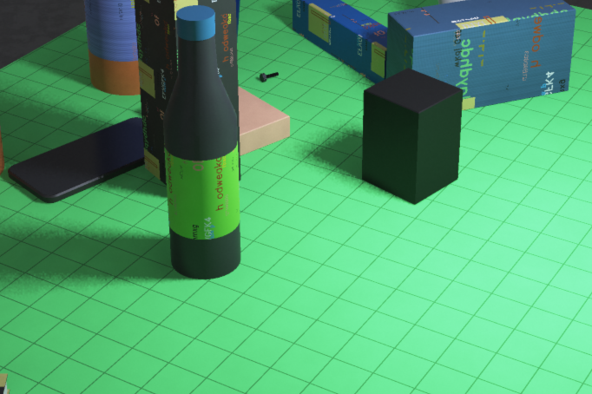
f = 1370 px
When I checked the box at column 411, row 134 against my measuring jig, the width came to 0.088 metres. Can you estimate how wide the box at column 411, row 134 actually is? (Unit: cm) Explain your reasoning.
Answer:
Real size ≈ 8.8 cm (as stated)
No estimate is needed, so the answer is 8.8 cm.
